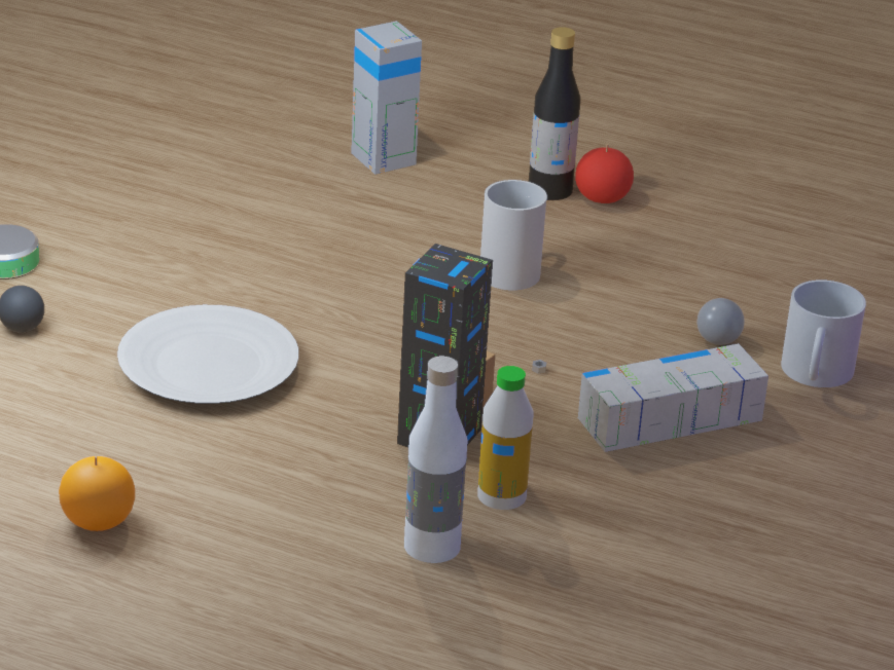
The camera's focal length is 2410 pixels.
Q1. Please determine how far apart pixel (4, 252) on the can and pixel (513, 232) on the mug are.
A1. 63 cm

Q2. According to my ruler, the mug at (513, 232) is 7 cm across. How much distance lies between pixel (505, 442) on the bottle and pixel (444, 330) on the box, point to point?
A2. 13 cm

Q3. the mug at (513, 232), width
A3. 7 cm

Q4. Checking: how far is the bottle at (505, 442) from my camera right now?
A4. 245 cm

